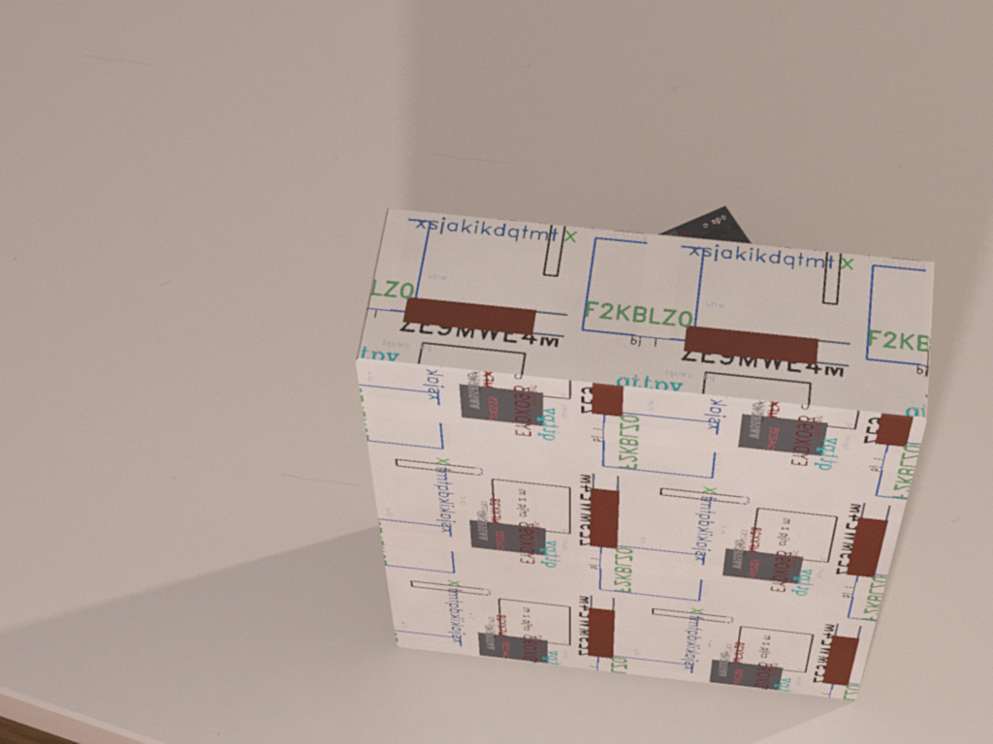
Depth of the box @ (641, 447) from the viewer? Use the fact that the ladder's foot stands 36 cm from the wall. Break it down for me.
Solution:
True size ~ 17.8 cm
Edge pixels: (365, 429), (910, 482)
Size in the image = sqrt((910 - 365)**2 + (482 - 429)**2) = 548 px
Focal length ~ 2310 px
Distance = focal length * true size / size in the image = 2310 * 17.8 / 548 = 75.0 cm
